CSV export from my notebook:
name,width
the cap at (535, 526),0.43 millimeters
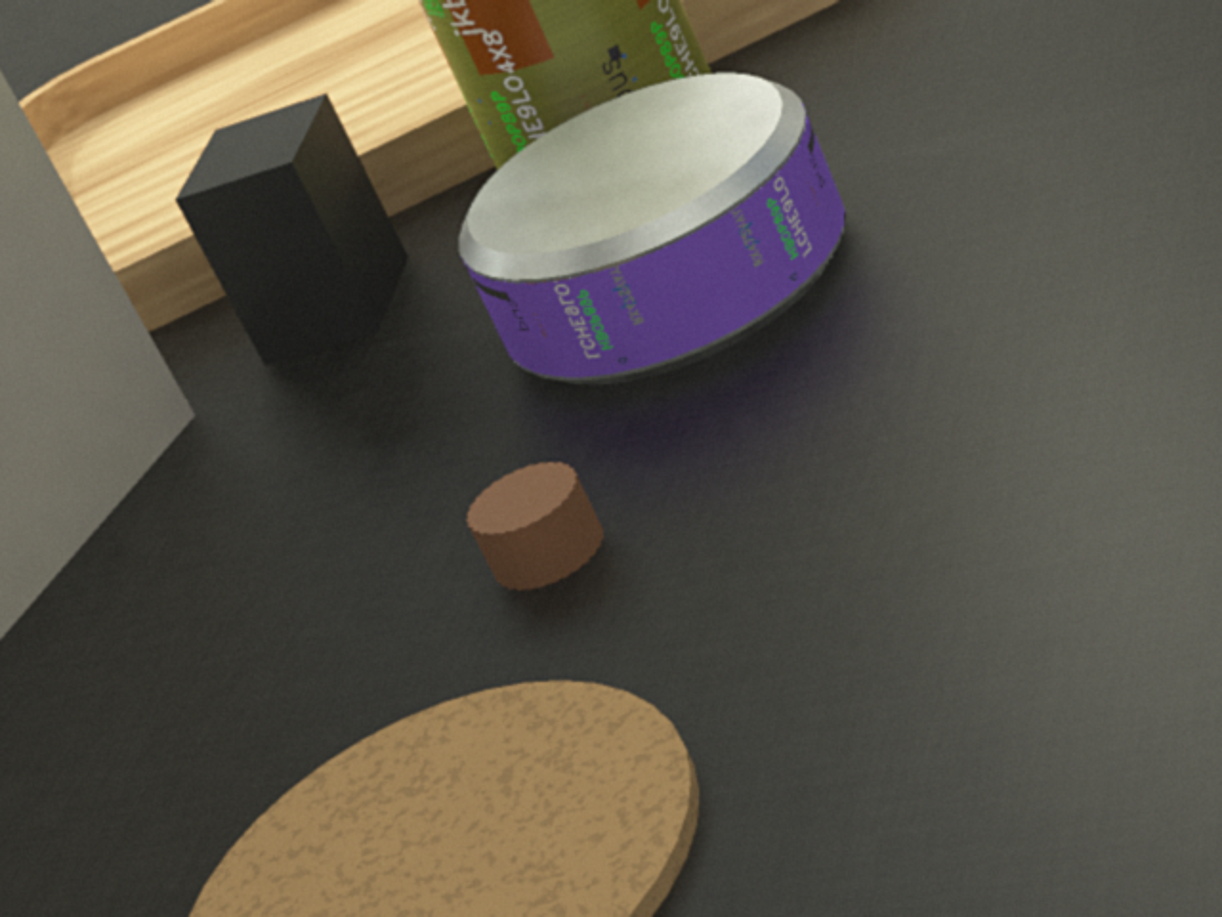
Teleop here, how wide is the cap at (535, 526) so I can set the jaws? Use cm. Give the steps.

0.43 millimeters can't be right, so I'll go by the picture.
Distance ≈ 53.3 cm
Edge pixels: (484, 551), (587, 500)
Size in the image = √((587 − 484)² + (551 − 500)²) = 115 px
Focal length ≈ 2680 px
Physical size = distance × size in the image / focal length = 53.3 × 115 / 2680 = 2.3 cm
